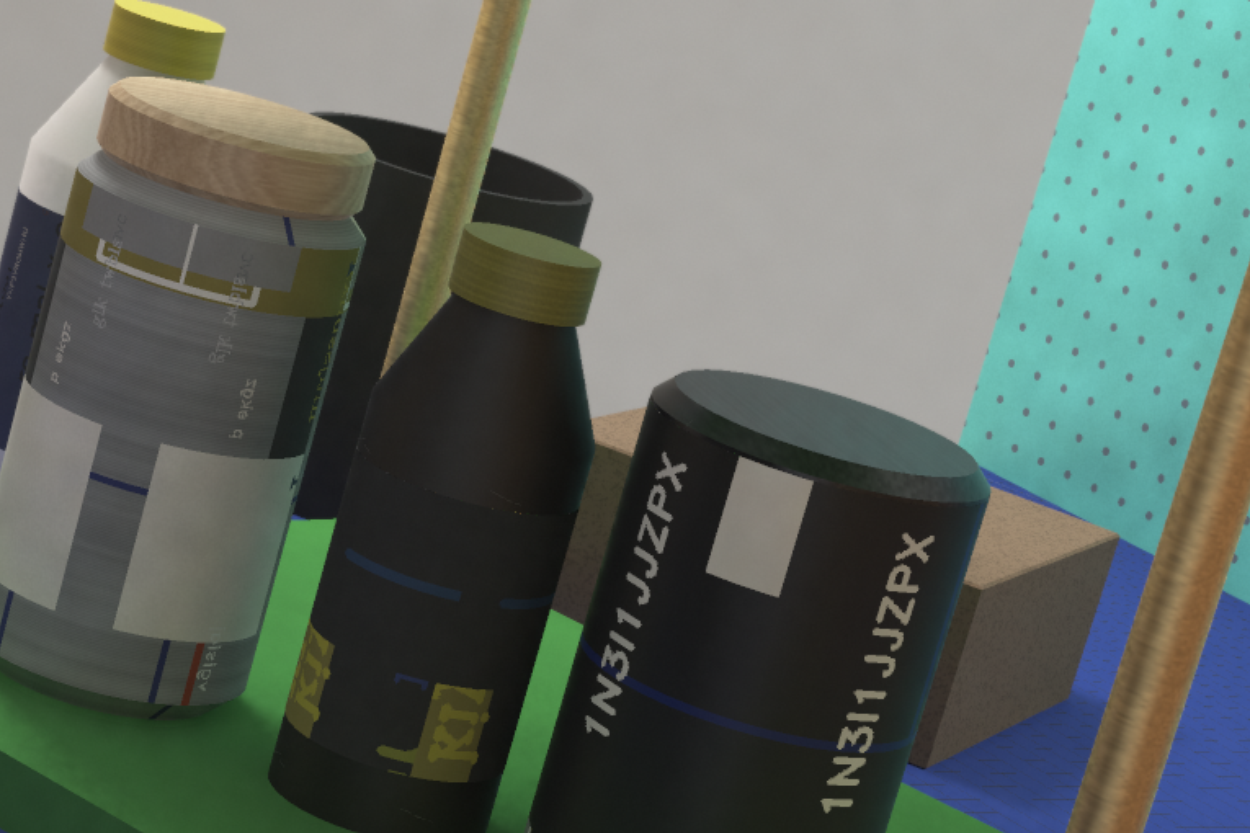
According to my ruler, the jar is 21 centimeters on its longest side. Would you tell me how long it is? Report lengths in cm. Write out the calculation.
True span ≈ 21.0 cm (from the question)
No estimate is needed, so the answer is 21.0 cm.
